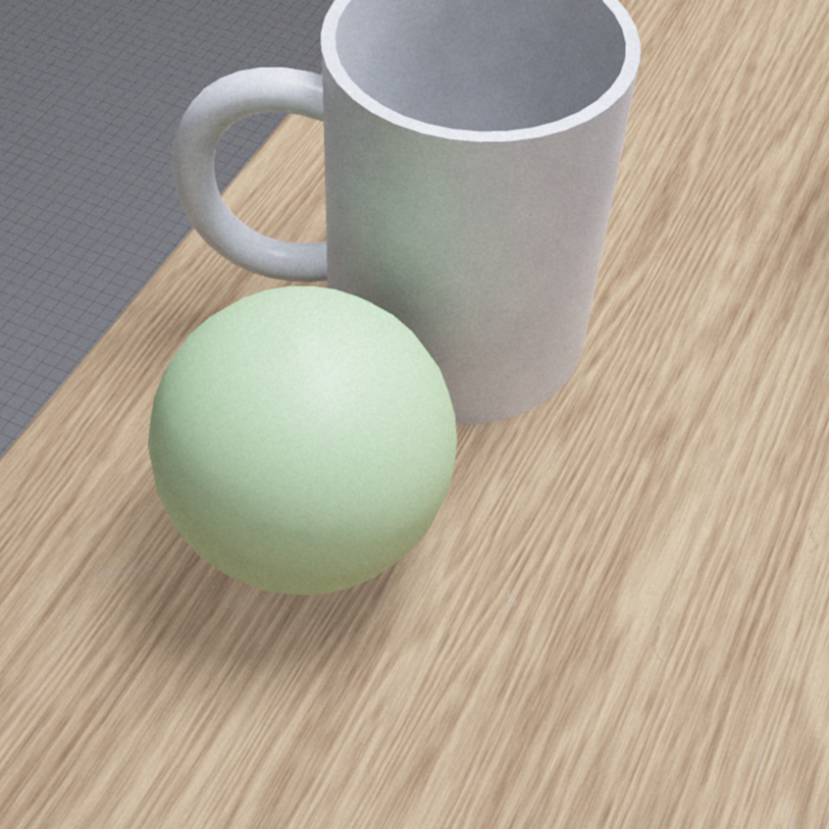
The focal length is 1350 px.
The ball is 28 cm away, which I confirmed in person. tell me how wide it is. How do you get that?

Depth = 28.0 cm (as stated)
Endpoints: (165, 369), (437, 511)
Apparent span = √((437 - 165)² + (511 - 369)²) = 307 px
True span = depth · apparent span / focal length = 28.0 · 307 / 1350 = 6.4 cm
